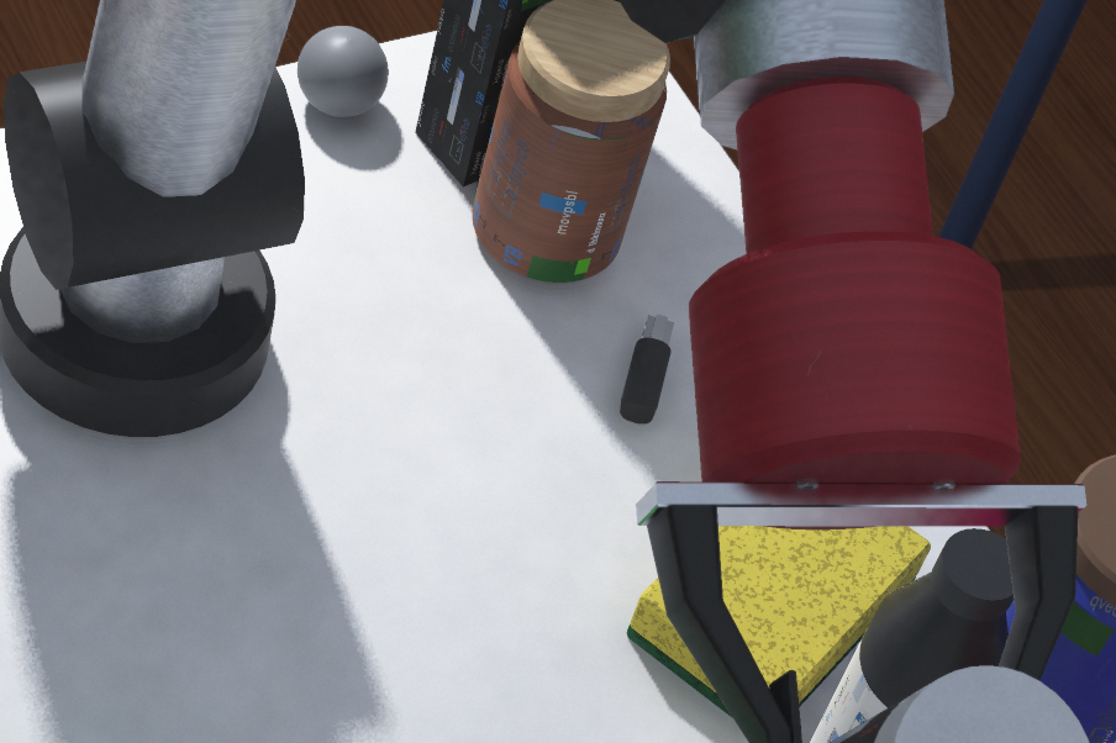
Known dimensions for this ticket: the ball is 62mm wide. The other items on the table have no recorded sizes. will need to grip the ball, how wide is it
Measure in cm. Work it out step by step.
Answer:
Actual span: about 6.2 cm (your figure)
Answer: 6.2 cm
